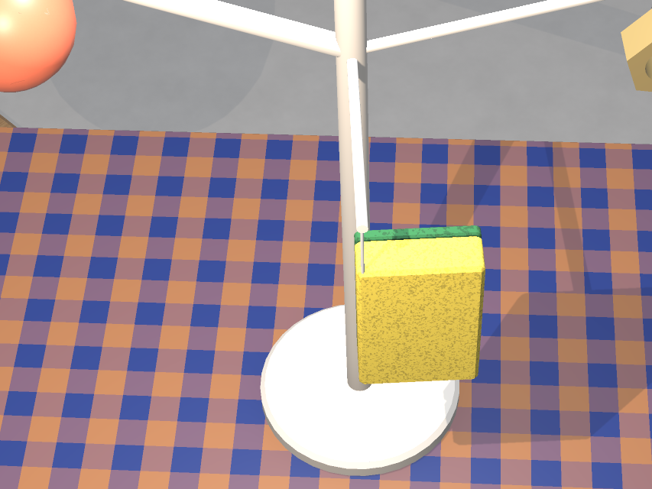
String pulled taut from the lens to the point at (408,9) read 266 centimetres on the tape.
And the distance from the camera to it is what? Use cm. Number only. 266
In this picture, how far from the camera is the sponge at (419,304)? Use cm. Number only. 83.7
